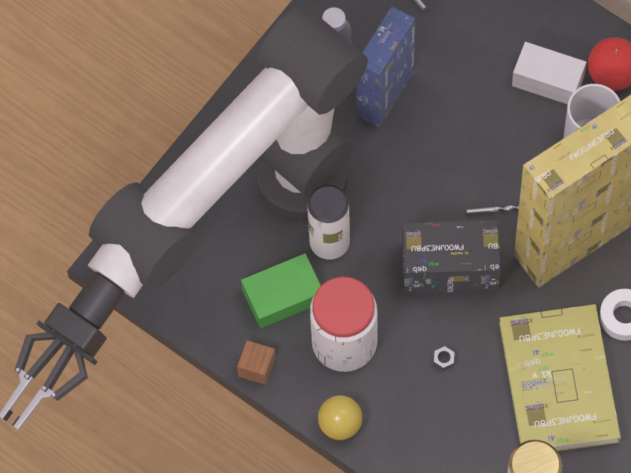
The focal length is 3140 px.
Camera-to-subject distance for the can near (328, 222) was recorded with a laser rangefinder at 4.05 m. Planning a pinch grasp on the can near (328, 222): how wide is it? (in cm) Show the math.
Depth = 405.0 cm (as stated)
Opposite edges: (308, 222), (348, 221)
Apparent span = sqrt((348 - 308)^2 + (222 - 221)^2) = 40 px
True span = depth * apparent span / focal length = 405.0 * 40 / 3140 = 5.2 cm
